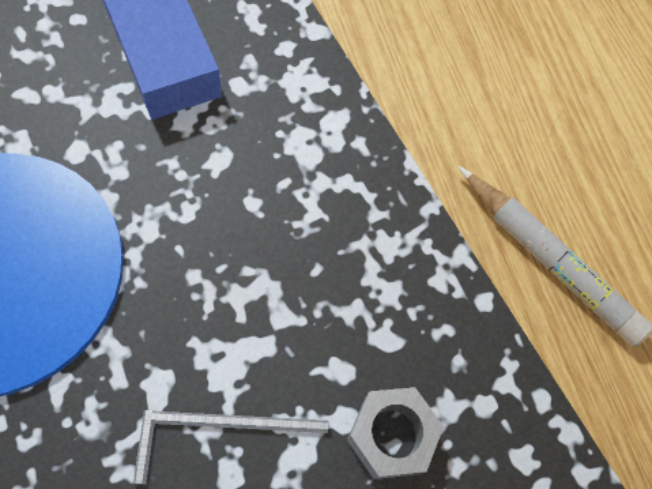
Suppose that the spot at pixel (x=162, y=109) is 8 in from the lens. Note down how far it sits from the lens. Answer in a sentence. The spot at pixel (x=162, y=109) sits 8 in from the camera.
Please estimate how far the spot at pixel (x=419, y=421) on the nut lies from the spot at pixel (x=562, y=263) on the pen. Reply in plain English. Straight-line distance, the spot at pixel (x=419, y=421) on the nut to the spot at pixel (x=562, y=263) on the pen: 2 in.
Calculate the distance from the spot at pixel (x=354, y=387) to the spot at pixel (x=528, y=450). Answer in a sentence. A straight line from the spot at pixel (x=354, y=387) to the spot at pixel (x=528, y=450) would be 2 in long.
